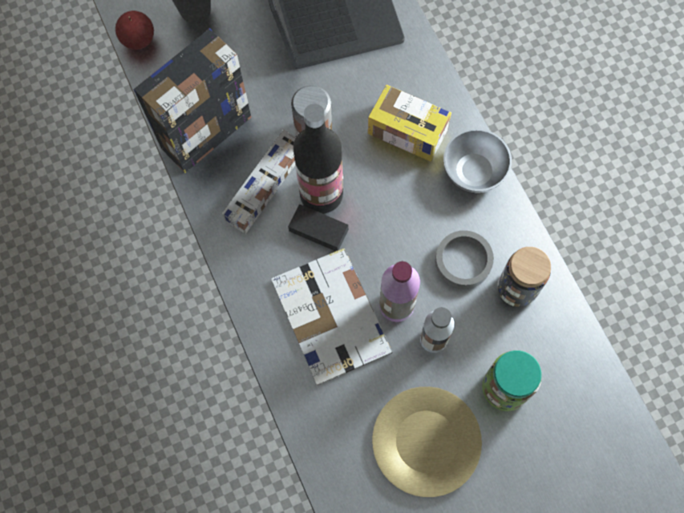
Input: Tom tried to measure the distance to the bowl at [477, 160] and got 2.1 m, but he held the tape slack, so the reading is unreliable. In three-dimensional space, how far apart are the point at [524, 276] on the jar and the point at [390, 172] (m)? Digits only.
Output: 0.33
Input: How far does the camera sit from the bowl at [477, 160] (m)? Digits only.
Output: 1.6
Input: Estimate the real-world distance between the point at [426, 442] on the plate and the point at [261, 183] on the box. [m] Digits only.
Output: 0.51
